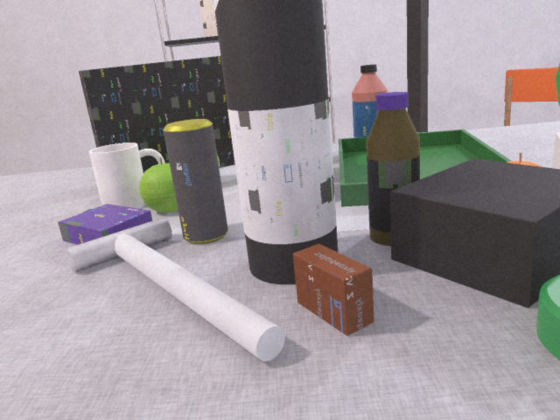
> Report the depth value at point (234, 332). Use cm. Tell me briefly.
The depth is 31.8 cm.
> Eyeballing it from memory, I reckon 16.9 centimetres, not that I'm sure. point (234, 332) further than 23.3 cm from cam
Yes
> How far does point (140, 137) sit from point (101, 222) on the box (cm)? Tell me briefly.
Around 27.2 cm, point to point.
